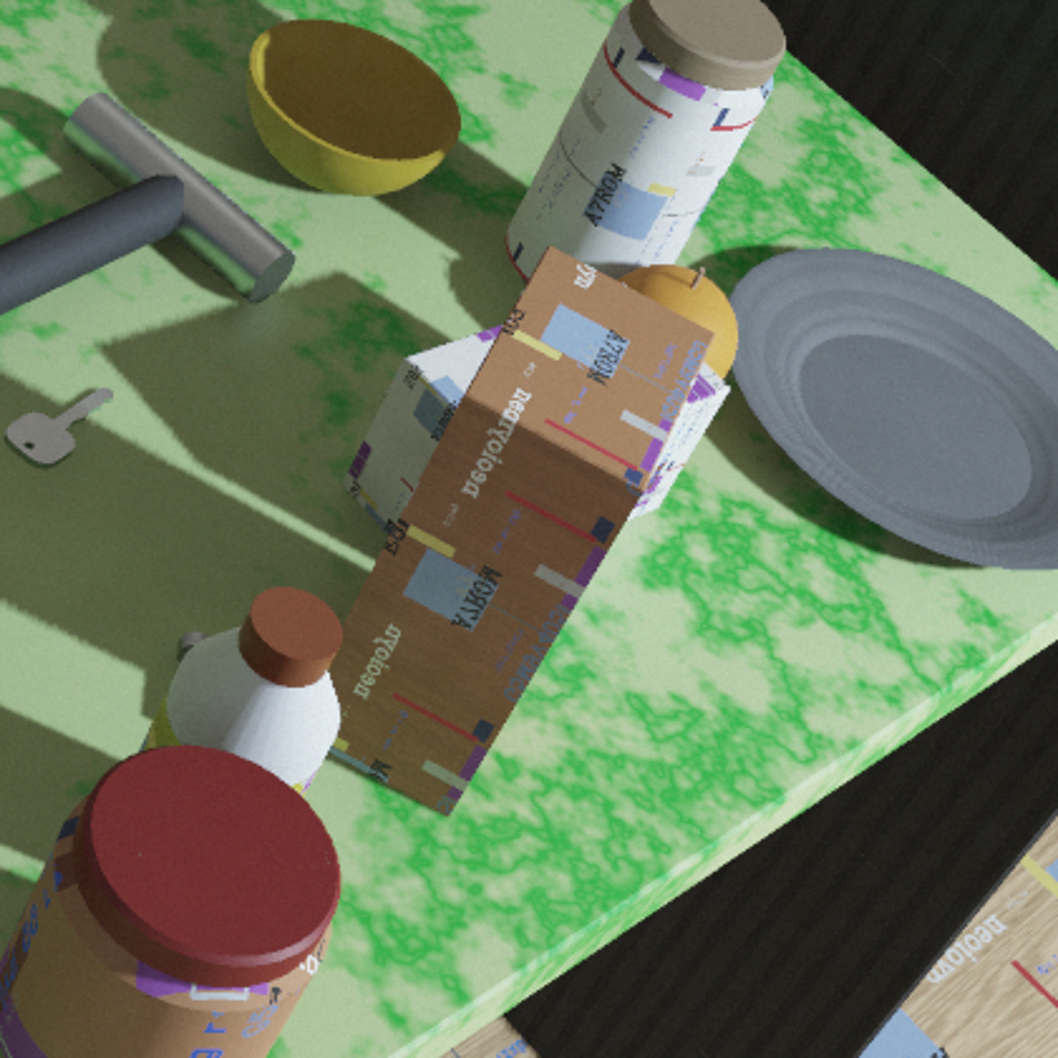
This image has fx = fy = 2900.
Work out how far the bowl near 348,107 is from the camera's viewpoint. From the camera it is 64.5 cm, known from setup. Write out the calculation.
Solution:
Distance from the camera = 64.5 cm (as stated)
So the depth is 64.5 cm.
